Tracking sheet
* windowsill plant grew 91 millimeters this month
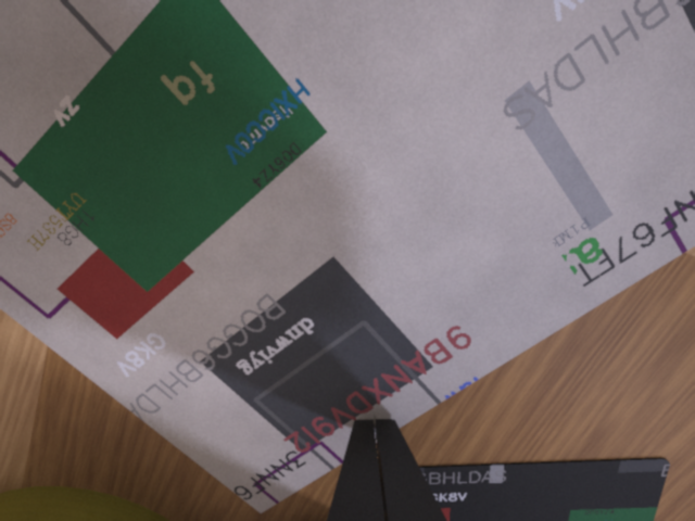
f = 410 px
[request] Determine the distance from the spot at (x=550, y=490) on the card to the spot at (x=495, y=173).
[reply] Approximately 112 millimeters.
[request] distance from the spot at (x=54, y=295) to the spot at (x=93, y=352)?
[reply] Approximately 20 millimeters.
